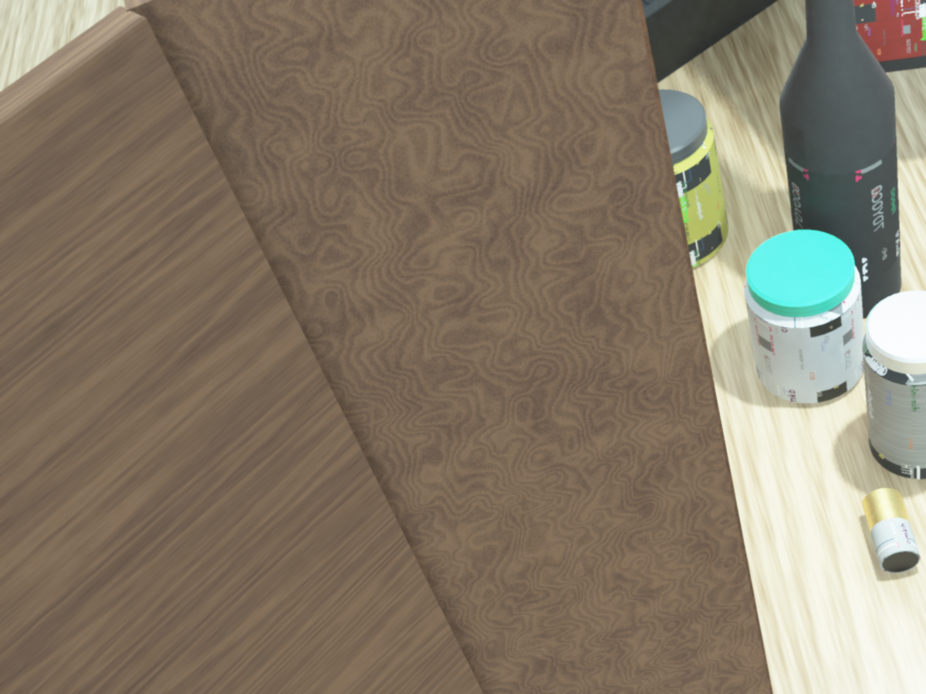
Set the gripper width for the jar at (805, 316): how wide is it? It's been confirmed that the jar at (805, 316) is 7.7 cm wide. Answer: 7.7 cm
